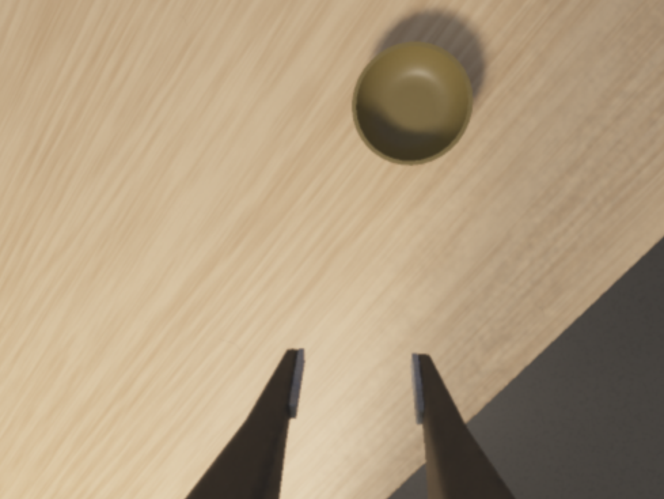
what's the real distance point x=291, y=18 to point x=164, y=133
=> I'd say 14 centimetres.
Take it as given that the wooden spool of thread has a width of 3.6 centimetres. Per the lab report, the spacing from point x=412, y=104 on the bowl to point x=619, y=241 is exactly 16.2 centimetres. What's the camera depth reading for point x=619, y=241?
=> 28.9 centimetres.
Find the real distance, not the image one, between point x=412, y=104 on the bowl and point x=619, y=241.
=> I get 16.2 centimetres.
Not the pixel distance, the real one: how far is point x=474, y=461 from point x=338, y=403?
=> Straight line: 28.3 centimetres.
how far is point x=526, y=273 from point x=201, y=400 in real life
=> 28.3 centimetres
